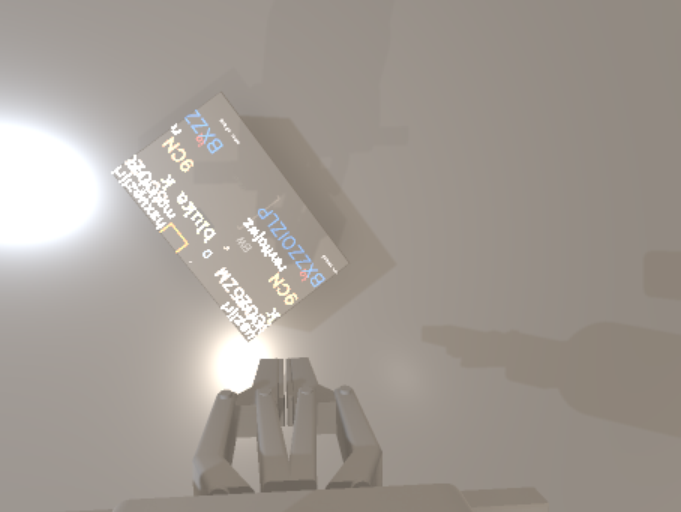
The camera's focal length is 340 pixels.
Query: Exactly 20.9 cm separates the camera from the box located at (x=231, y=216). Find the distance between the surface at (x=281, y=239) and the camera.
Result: 21.8 cm
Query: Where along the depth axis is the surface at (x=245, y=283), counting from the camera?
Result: 21.6 cm
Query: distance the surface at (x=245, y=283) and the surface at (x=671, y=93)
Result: 39.8 cm
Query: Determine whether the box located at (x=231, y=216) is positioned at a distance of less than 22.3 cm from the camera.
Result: Yes
